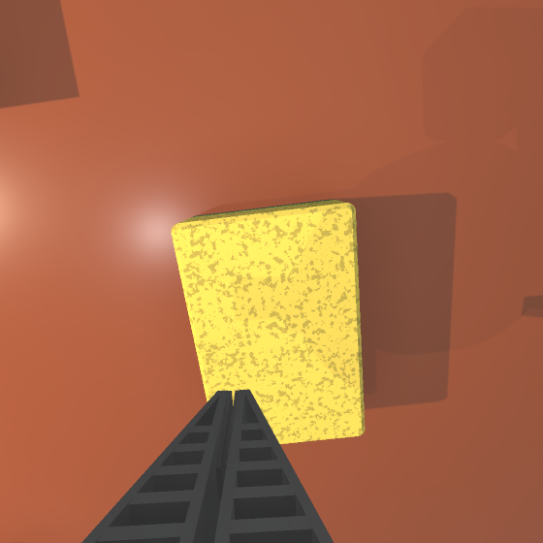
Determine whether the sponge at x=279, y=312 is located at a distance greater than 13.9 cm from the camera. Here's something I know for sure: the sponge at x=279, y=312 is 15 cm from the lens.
yep

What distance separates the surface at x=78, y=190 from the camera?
16.9 cm

